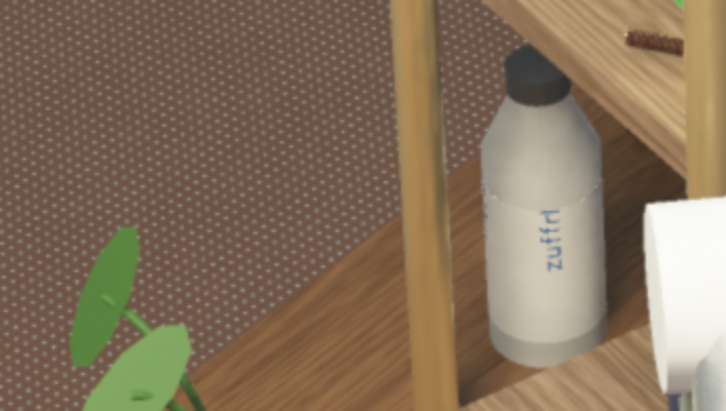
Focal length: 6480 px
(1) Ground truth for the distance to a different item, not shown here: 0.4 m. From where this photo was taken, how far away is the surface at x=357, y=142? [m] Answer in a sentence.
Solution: Relative to the camera, the surface at x=357, y=142 sits at a depth of 4.5 m.
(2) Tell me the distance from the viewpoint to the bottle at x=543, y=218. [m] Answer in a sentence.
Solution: The distance from the camera to the bottle at x=543, y=218 is 2.9 m.
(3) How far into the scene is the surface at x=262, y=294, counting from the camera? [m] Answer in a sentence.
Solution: The camera sees the surface at x=262, y=294 at a depth of 4.4 m.
